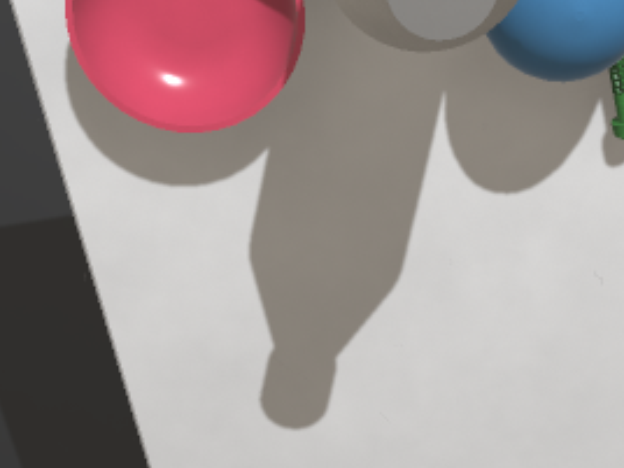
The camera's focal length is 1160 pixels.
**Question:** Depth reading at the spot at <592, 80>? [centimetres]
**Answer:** approximately 50.5 cm

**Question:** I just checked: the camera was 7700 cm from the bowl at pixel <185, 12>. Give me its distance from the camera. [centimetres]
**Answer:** 7700 cm can't be right. It looks like about 49.3 cm.

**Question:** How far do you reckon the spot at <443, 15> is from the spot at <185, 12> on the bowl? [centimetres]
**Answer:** approximately 20.3 cm

